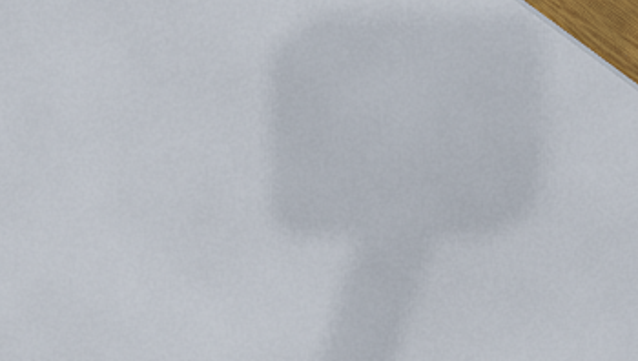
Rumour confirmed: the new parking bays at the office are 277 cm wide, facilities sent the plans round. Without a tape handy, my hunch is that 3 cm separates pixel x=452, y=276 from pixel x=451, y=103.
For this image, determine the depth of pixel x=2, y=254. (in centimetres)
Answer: approximately 16.6 cm
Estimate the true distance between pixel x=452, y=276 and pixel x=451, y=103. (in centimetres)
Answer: approximately 3.6 cm
